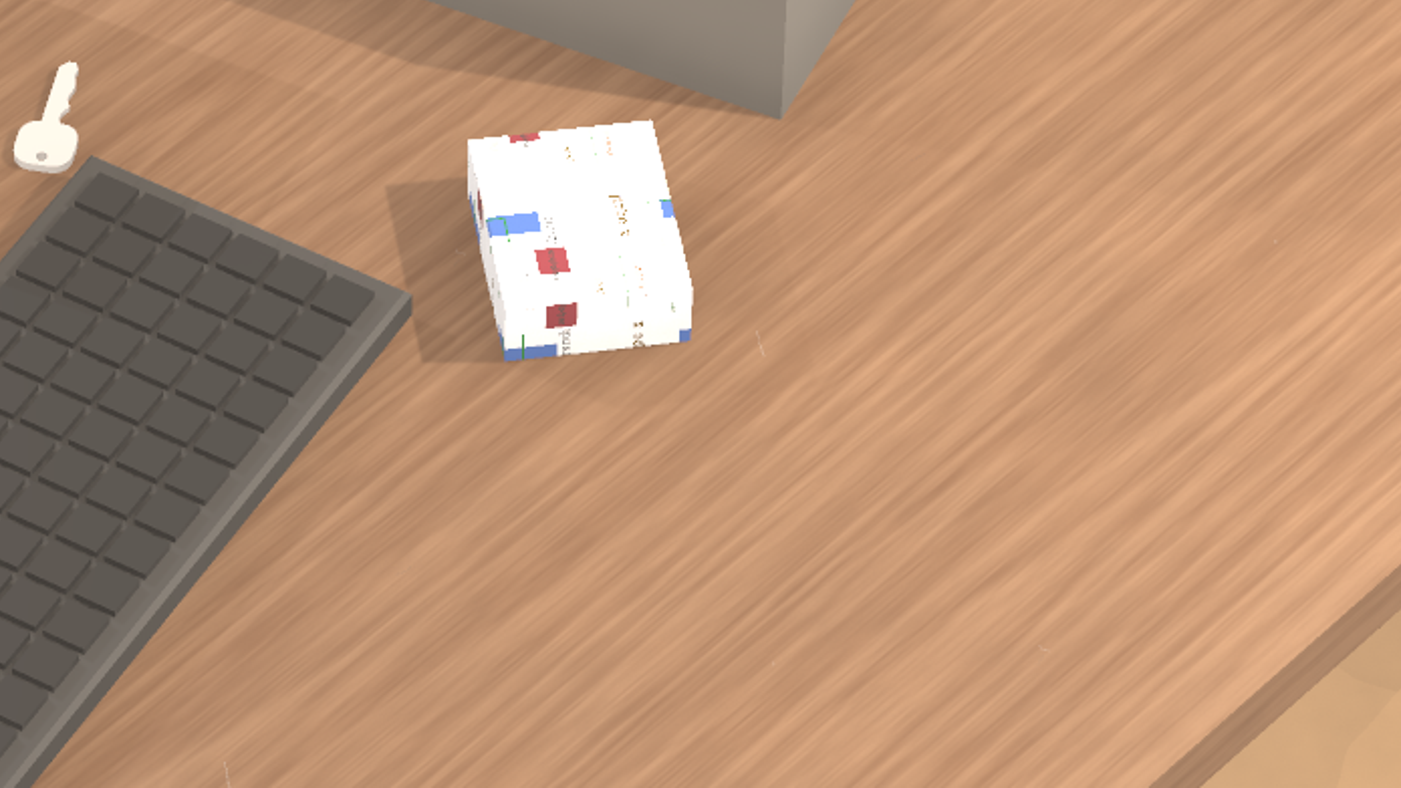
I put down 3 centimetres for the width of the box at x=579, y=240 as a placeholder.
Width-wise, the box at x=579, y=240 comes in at 7 centimetres.
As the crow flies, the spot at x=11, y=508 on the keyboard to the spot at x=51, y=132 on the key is 19 centimetres.
